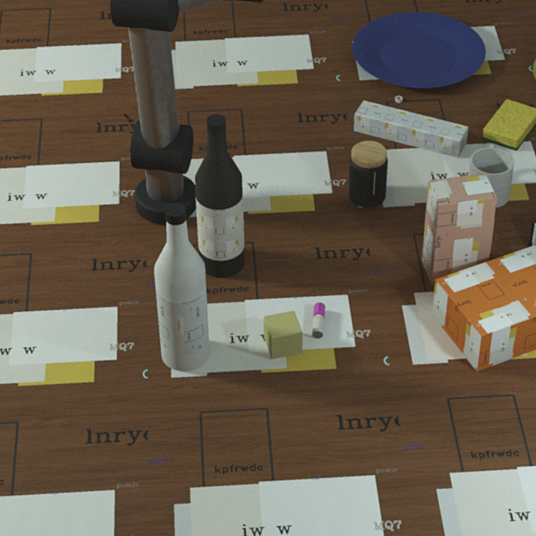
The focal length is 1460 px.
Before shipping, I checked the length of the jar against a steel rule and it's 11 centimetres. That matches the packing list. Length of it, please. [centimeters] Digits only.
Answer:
11
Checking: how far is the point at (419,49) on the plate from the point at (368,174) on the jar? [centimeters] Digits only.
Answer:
48
